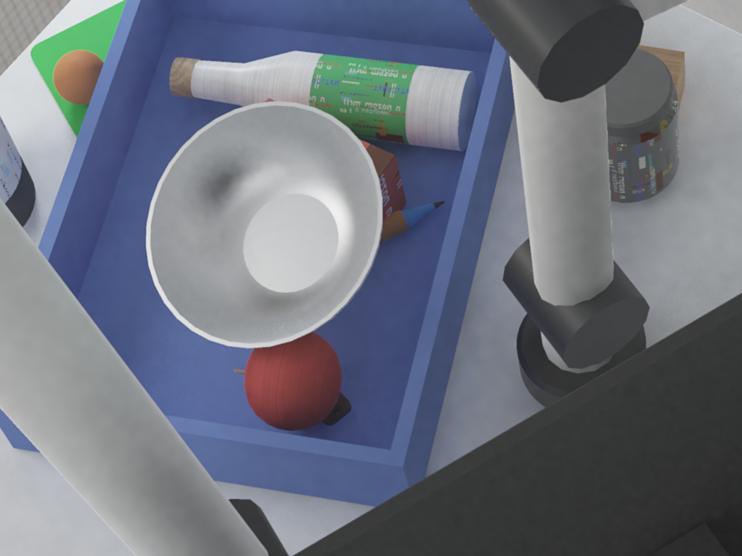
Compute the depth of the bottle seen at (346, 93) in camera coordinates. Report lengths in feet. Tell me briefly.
Looks like 5.2ft.
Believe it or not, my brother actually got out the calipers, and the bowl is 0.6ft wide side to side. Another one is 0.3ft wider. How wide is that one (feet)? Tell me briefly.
It works out to 0.9ft.
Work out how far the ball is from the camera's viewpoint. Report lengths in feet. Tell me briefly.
It's 5.7ft away.
